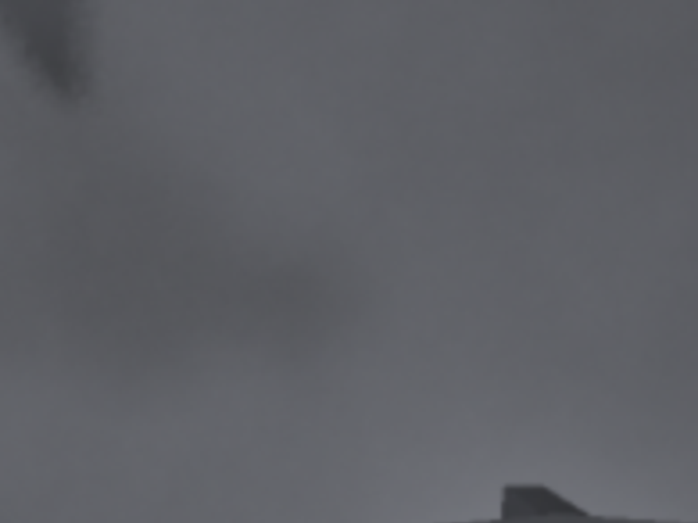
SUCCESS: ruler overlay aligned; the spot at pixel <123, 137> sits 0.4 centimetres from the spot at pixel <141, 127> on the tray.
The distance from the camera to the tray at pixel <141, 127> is 17.7 centimetres.
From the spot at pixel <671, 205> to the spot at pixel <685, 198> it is 0.3 centimetres.
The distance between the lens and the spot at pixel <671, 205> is 21.1 centimetres.
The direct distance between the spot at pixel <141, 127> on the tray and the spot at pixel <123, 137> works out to 0.4 centimetres.
